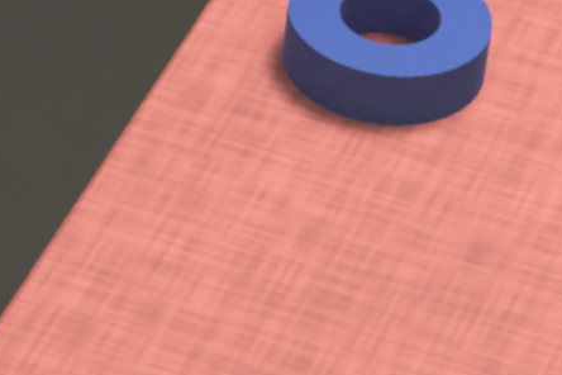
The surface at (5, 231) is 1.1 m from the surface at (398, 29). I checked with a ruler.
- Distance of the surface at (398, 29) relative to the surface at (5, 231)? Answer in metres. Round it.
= 1.1
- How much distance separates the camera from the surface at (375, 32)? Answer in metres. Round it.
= 1.4
